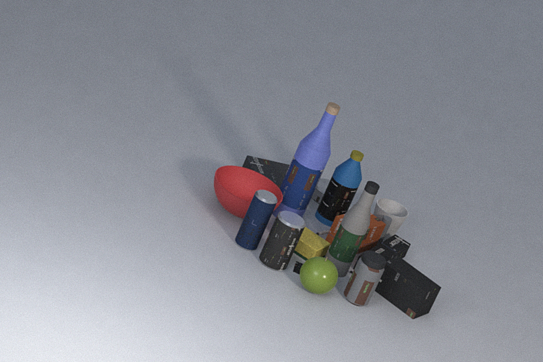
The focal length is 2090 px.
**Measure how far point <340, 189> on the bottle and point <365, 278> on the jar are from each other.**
34 cm

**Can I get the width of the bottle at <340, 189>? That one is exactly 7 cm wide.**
7 cm

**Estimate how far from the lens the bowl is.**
516 cm

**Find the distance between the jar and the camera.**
488 cm

